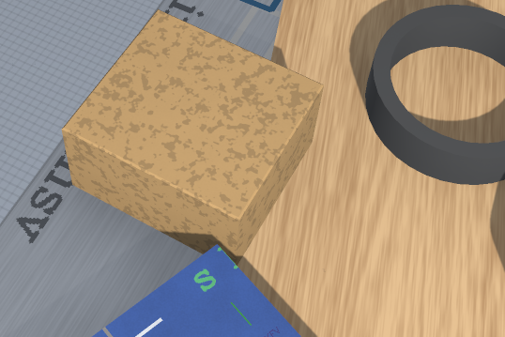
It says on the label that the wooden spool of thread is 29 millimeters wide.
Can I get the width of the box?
98 millimeters
